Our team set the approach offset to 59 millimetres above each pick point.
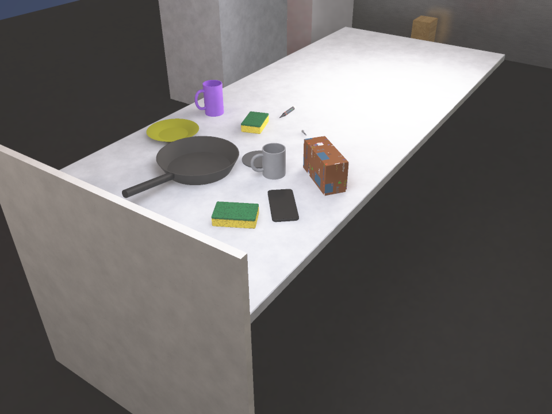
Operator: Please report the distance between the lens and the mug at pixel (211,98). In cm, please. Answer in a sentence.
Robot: The scene depth at the mug at pixel (211,98) is 183.1 cm.
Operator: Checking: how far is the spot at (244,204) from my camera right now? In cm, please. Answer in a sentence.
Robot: Along the camera's viewing axis, the spot at (244,204) is 135.9 cm out.
